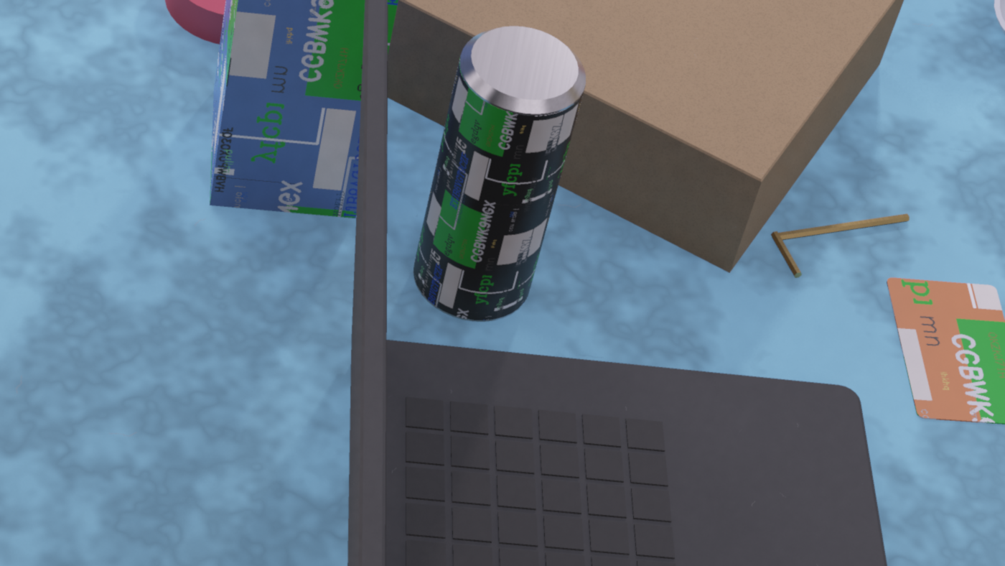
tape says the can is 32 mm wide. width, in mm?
32 mm
